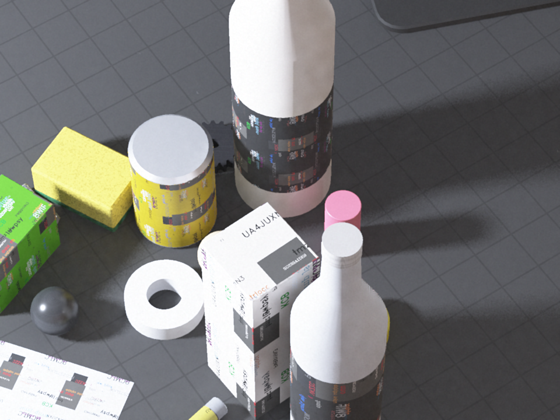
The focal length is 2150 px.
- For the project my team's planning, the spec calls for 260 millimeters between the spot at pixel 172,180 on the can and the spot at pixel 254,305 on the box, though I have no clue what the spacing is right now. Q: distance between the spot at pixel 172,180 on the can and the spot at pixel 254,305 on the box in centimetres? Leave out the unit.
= 20
